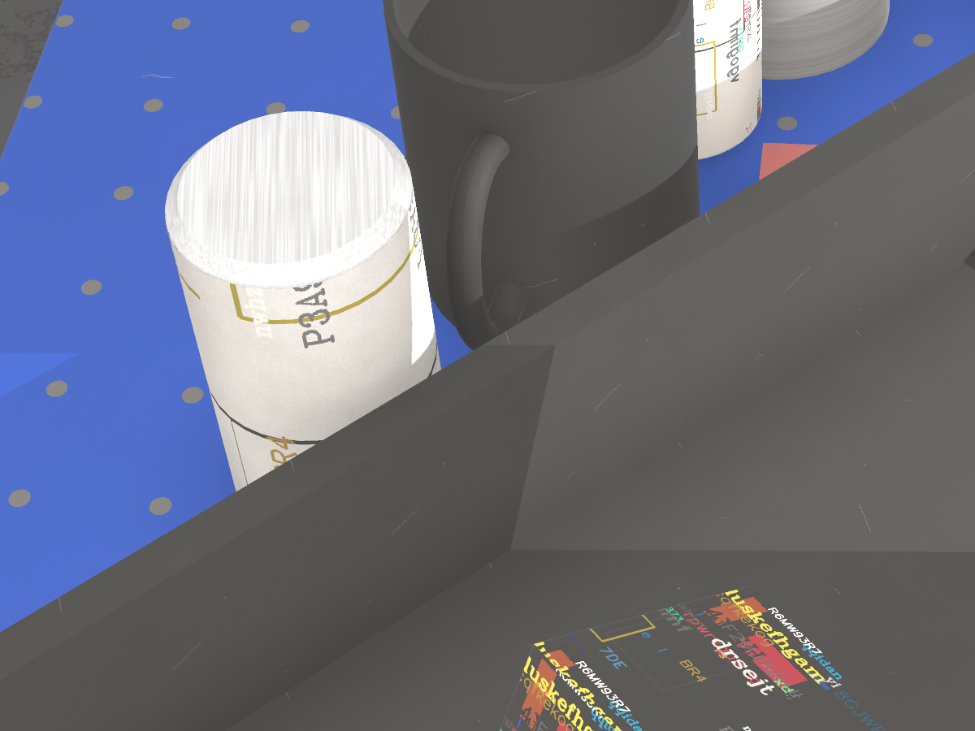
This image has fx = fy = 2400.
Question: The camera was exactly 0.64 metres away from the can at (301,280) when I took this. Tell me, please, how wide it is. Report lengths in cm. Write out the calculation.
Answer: Depth ≈ 64.0 cm (your figure)
Edges: (191, 318), (424, 257)
Span in the image = √((424 − 191)² + (318 − 257)²) = 241 px
Real span = depth × span in the image / focal length = 64.0 × 241 / 2400 = 6.4 cm
